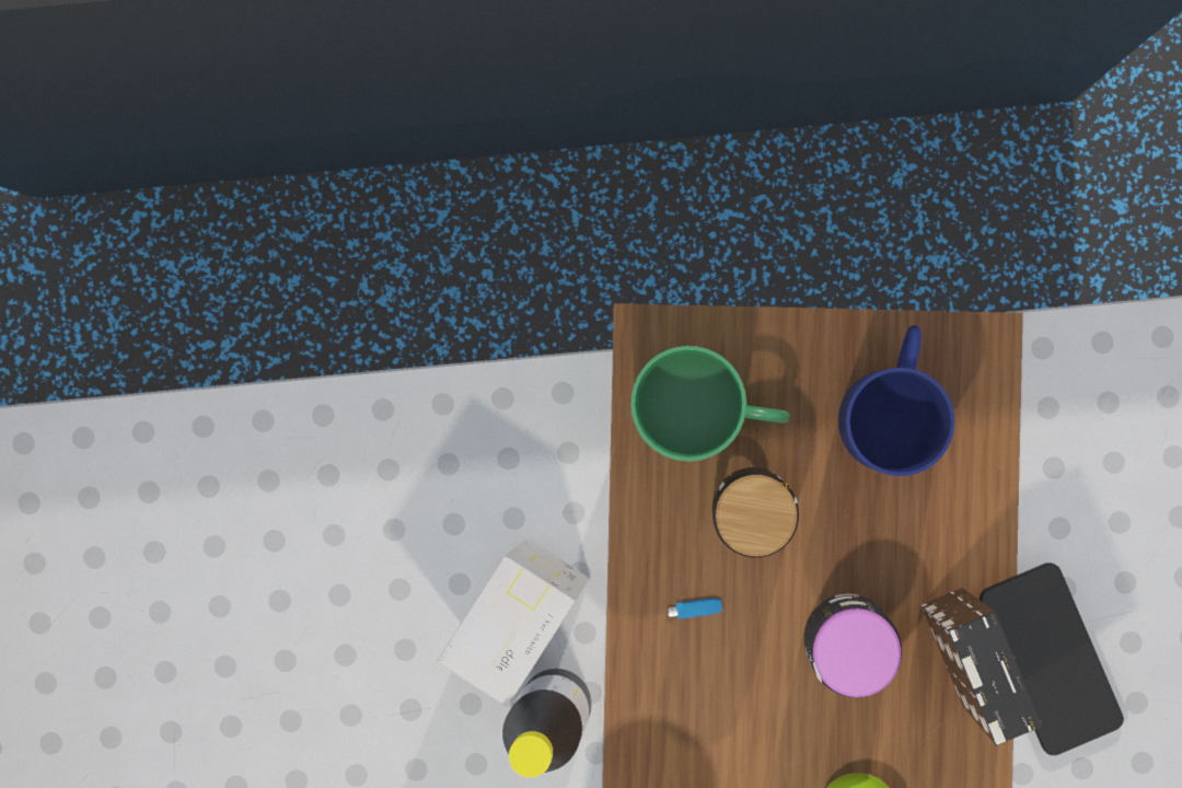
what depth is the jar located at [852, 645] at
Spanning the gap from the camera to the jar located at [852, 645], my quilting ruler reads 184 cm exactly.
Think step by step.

Distance ≈ 184.0 cm (given)
There's nothing to calculate: the depth is 184.0 cm.
